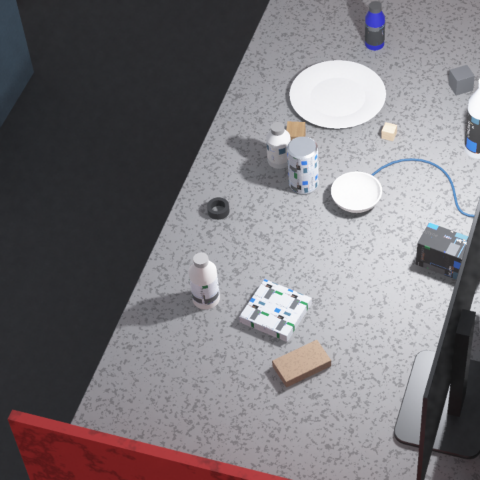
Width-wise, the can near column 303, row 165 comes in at 0.06 m.
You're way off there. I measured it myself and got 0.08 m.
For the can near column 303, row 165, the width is 0.08 m.
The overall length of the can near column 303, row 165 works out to 0.16 m.
